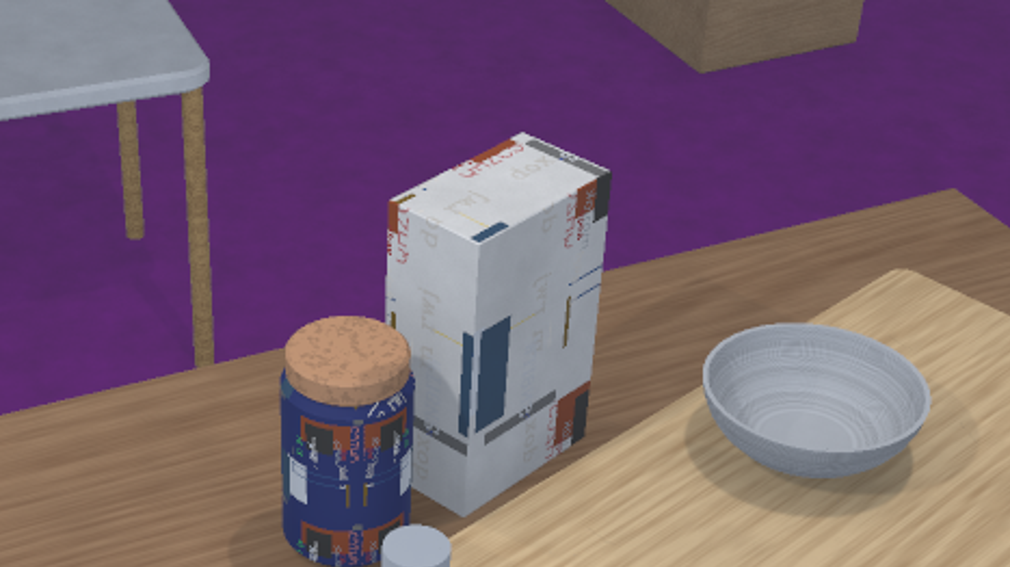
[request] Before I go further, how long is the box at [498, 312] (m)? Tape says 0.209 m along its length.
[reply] 0.209
